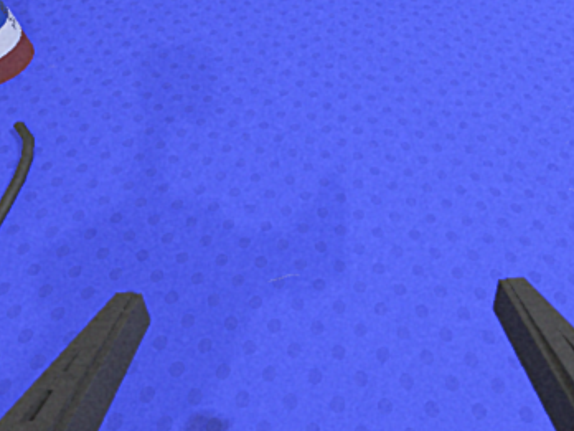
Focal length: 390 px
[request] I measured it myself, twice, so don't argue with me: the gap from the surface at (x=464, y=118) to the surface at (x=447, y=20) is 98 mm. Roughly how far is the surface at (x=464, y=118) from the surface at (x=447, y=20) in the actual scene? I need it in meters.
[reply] A string stretched from the surface at (x=464, y=118) to the surface at (x=447, y=20) would measure 0.098 meters.
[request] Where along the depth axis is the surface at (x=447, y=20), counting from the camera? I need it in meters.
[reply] In camera coordinates, the surface at (x=447, y=20) has a depth of 0.265 meters.
